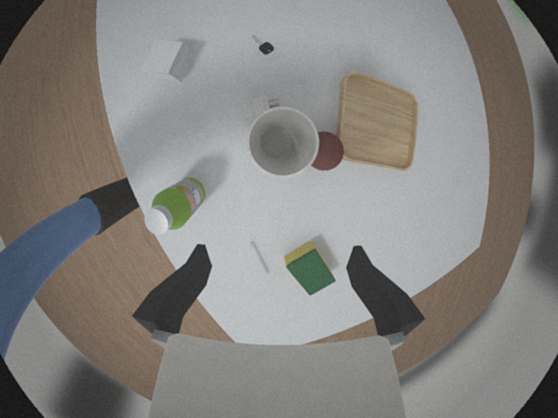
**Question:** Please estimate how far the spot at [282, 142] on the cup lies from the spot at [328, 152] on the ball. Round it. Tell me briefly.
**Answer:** approx 0.08 m

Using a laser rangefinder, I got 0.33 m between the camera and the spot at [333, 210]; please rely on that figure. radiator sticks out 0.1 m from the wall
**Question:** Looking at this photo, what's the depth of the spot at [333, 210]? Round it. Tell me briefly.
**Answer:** 0.33 m, as you mentioned.

